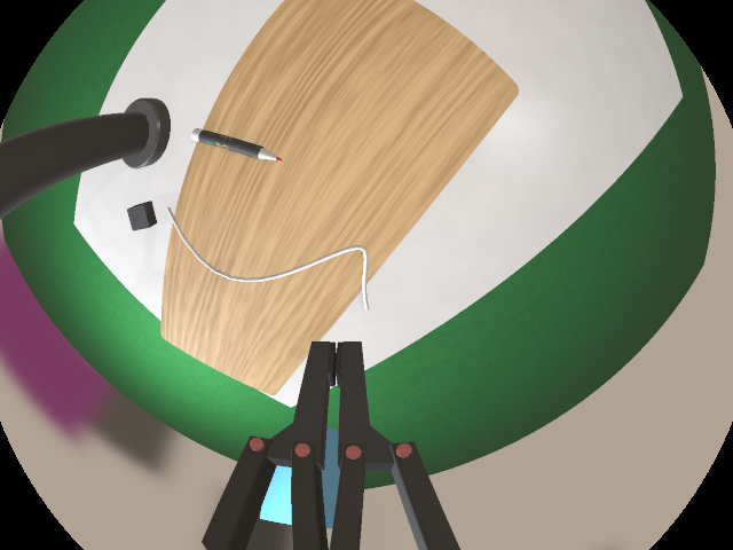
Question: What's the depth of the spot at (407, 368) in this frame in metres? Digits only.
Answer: 1.536

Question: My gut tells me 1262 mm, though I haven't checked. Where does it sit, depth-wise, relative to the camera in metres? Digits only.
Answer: 1.536

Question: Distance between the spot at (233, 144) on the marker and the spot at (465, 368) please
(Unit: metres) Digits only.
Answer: 1.807

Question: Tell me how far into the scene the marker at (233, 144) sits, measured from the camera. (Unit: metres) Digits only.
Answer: 0.197

